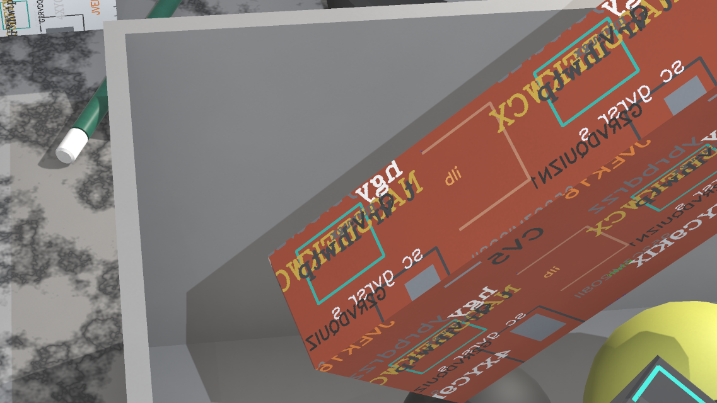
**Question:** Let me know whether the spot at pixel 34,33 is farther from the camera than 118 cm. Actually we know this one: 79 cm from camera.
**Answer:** No.

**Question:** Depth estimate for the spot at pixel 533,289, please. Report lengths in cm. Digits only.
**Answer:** 51.5

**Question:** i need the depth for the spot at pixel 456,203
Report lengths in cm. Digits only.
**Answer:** 48.8

